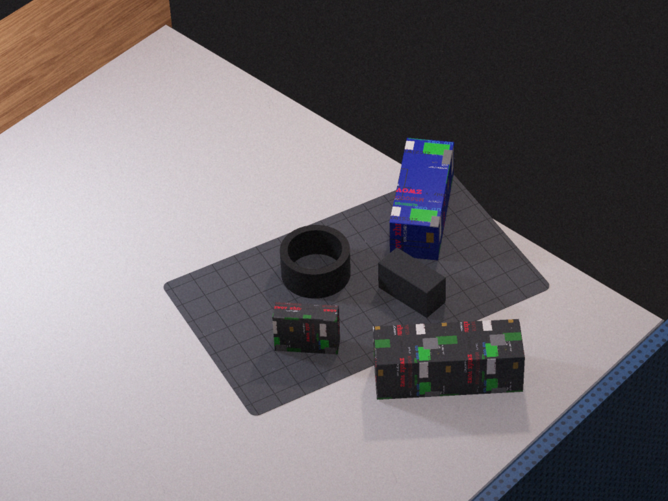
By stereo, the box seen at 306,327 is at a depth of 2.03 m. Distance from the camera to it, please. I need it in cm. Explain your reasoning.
Distance from the camera = 203.0 cm, as given
Answer: 203.0 cm
